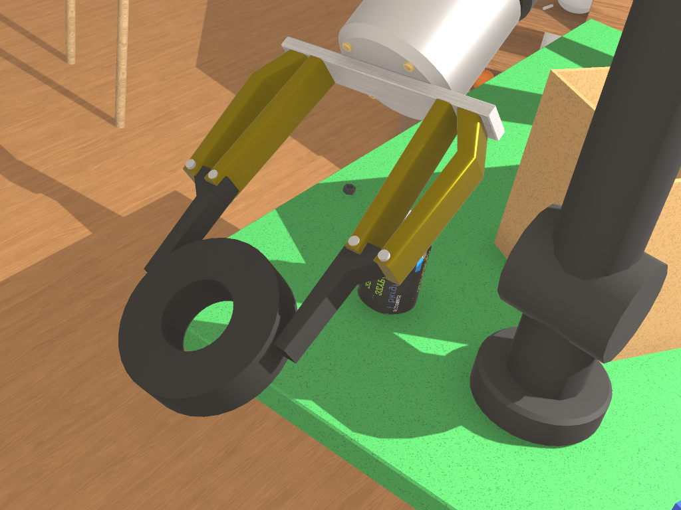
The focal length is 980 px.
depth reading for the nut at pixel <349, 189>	1137 mm.
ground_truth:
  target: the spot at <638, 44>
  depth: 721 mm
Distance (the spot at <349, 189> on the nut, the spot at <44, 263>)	1382 mm.
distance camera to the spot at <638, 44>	721 mm.
